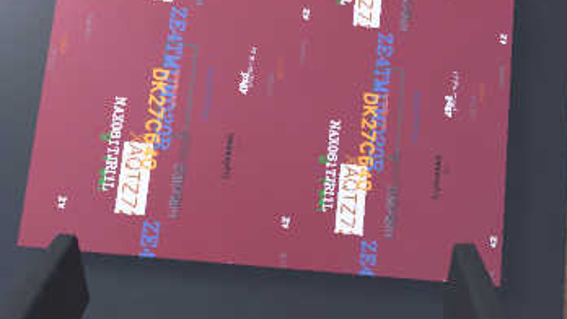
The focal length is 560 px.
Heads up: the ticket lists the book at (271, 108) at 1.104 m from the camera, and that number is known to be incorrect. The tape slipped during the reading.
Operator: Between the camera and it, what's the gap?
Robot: 0.236 m.
